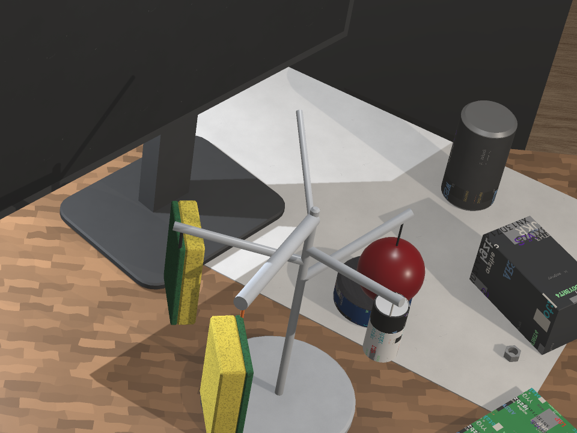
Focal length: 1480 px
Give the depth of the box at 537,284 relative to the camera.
1.57m

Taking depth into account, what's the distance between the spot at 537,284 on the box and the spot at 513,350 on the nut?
0.08m

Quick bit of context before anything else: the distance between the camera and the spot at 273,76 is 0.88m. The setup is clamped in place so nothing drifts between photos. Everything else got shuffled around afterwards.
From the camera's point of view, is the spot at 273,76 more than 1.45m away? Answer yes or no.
no

